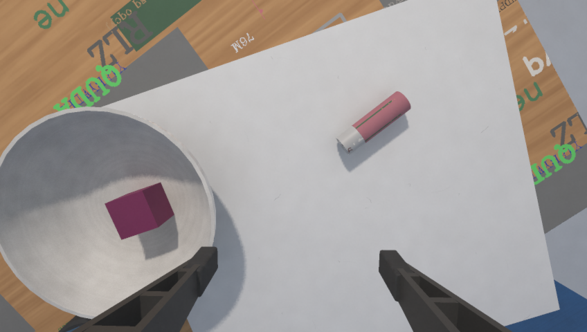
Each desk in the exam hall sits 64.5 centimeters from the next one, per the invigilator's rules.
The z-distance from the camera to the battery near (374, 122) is 25.2 centimeters.
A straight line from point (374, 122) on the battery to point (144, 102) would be 21.6 centimeters long.
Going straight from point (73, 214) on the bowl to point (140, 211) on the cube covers 8.4 centimeters.
